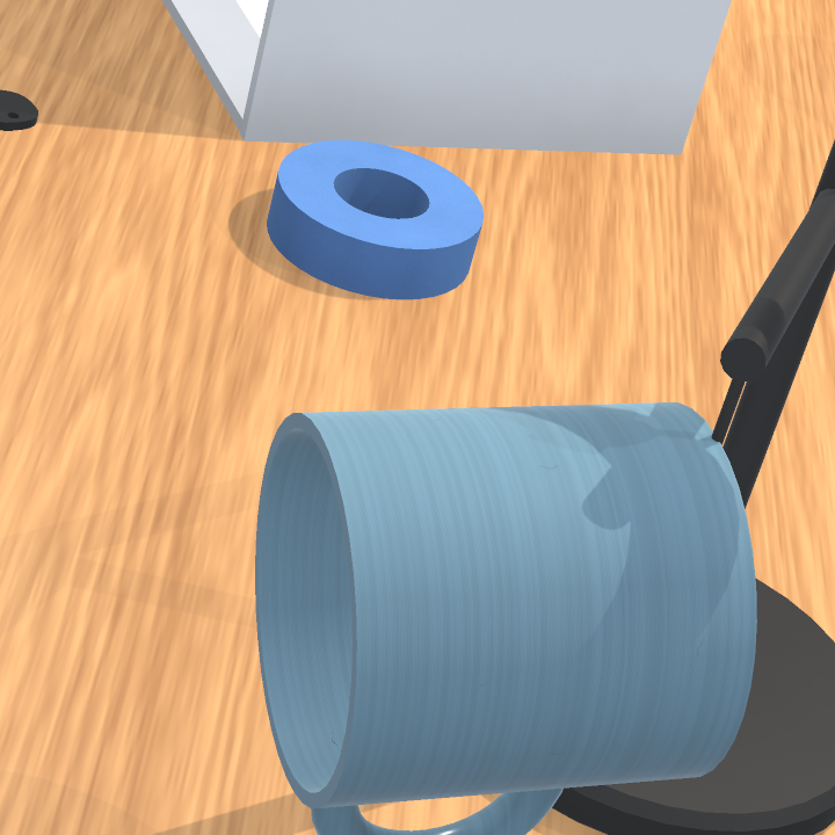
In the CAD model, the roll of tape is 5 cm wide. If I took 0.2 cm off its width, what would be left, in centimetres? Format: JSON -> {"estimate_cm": 4.8}
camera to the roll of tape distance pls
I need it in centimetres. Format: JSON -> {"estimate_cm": 59}
